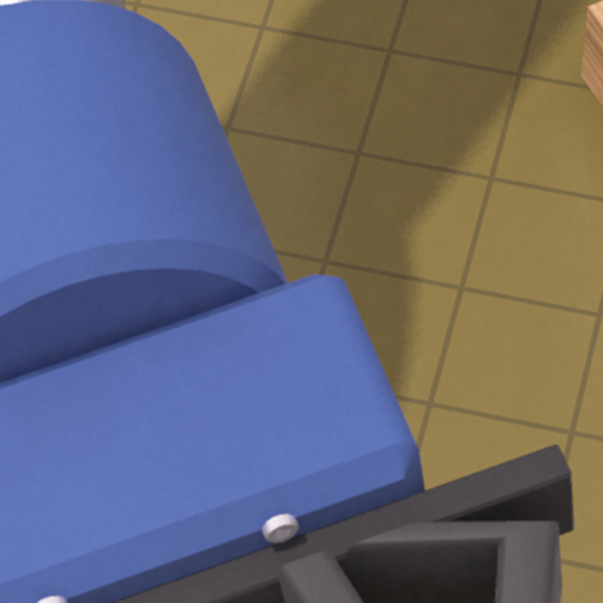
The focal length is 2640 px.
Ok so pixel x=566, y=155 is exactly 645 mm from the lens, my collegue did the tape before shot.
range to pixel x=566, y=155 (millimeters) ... 645
